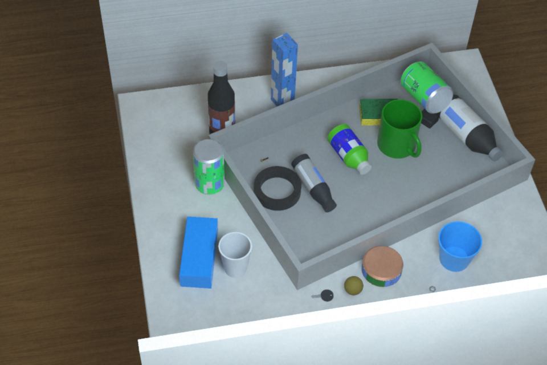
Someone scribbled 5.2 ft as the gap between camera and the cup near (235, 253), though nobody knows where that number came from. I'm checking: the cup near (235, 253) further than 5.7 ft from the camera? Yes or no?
yes
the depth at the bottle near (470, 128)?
7.5 ft
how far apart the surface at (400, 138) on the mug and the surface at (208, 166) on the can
1.4 ft
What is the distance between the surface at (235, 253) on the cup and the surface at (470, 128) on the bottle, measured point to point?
2 ft
